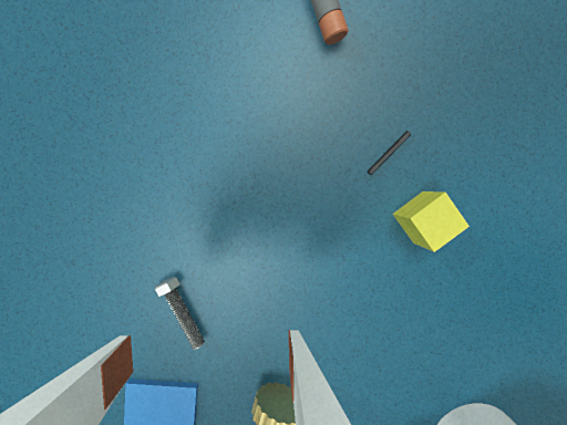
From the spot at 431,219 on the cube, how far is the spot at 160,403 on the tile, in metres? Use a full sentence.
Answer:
Measured point to point, the spot at 431,219 on the cube and the spot at 160,403 on the tile are 0.241 meters apart.
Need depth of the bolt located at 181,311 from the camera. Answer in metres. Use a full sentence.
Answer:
The camera is separated from the bolt located at 181,311 by 0.204 meters.
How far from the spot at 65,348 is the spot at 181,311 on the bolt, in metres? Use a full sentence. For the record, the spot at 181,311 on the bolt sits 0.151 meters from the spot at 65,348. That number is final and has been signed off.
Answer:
A straight line from the spot at 181,311 on the bolt to the spot at 65,348 would be 0.151 meters long.
